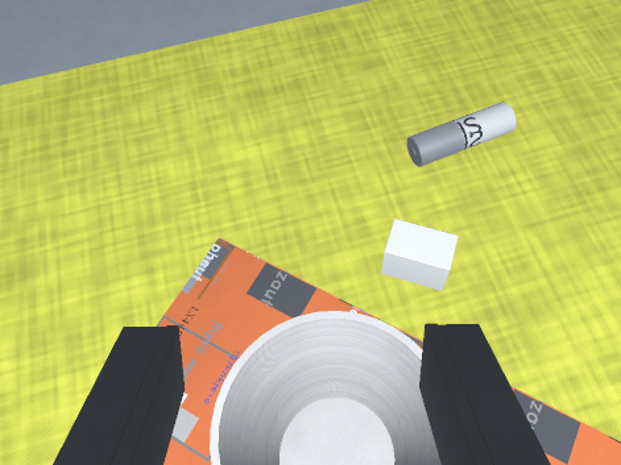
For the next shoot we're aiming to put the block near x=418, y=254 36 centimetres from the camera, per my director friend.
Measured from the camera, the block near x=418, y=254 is 31.2 centimetres away.
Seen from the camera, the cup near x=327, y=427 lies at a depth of 28.3 centimetres.
